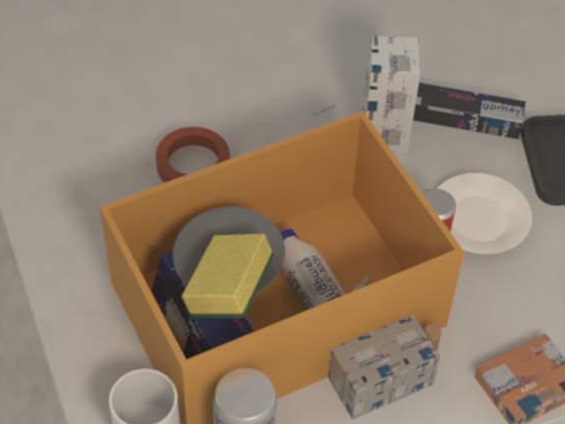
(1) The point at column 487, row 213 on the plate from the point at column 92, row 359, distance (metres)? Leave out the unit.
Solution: 0.6
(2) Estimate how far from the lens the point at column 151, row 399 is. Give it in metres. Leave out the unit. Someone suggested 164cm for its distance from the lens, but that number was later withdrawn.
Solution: 1.54
